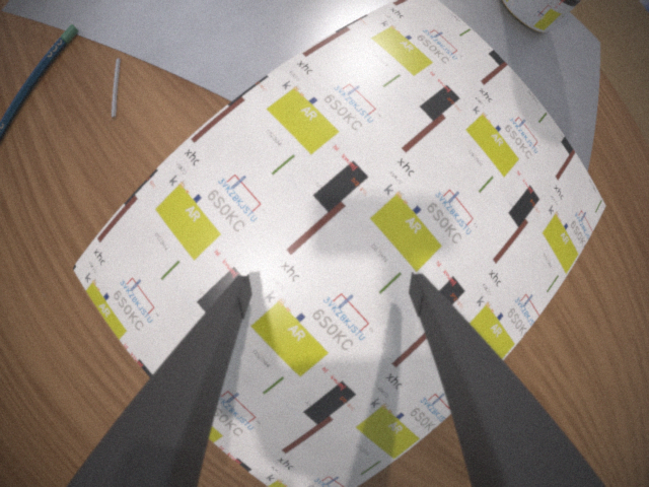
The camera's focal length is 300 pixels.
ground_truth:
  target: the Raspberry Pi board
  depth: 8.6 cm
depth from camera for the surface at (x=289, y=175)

14.4 cm

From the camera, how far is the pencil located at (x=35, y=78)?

13.1 cm

